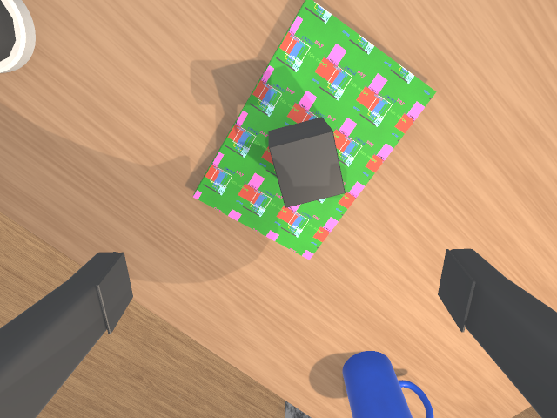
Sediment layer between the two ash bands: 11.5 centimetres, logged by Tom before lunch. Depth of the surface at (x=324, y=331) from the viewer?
It's about 54.6 centimetres away.
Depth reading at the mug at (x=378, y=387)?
That's 50.2 centimetres.
